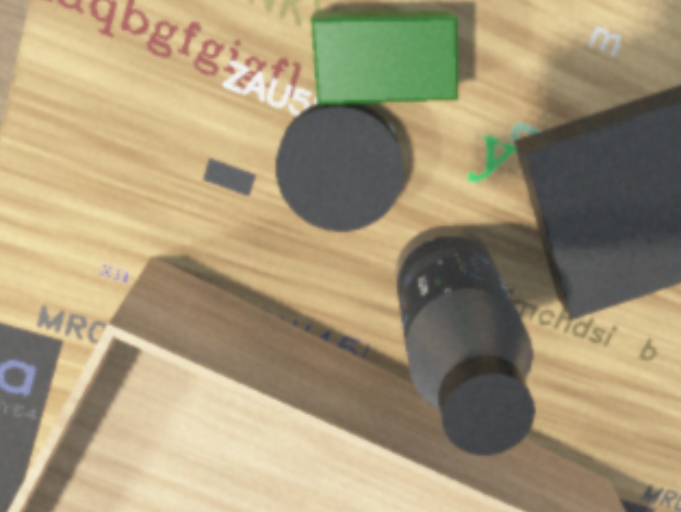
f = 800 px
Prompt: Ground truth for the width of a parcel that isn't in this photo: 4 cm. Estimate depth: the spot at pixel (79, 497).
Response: 40.5 cm.

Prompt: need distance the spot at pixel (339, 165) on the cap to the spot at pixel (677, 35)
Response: 15.4 cm.

